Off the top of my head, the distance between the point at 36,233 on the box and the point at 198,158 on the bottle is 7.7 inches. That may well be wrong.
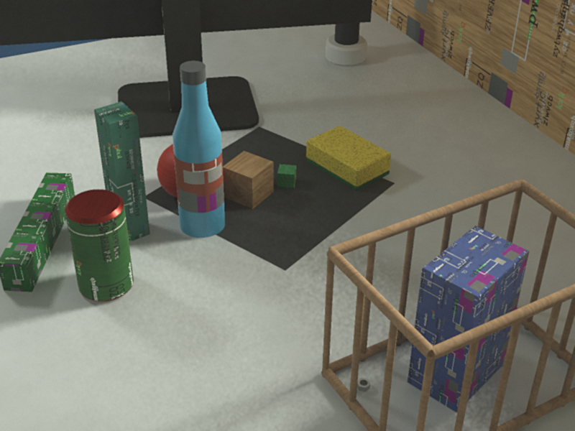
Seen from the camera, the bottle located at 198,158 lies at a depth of 41.3 inches.
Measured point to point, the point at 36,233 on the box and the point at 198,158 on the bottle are 8.6 inches apart.
